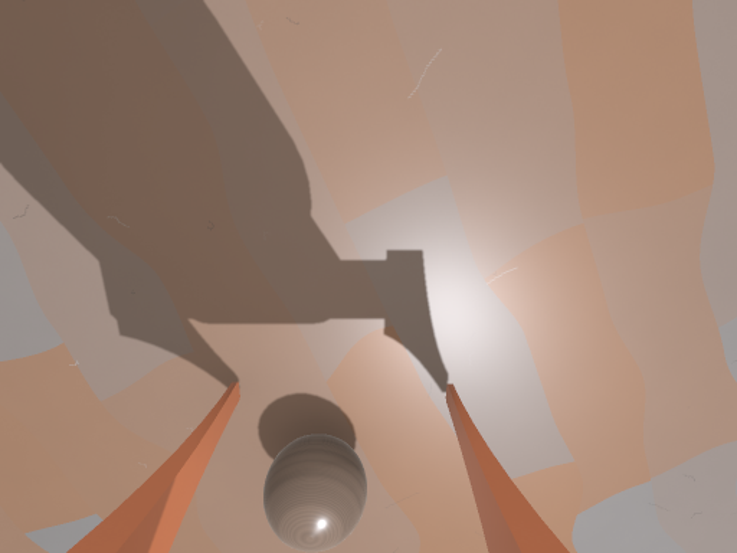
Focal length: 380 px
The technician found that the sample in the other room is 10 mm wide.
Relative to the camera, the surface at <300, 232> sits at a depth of 137 mm.
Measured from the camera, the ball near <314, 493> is 130 mm away.
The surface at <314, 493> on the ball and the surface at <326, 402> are 36 mm apart.
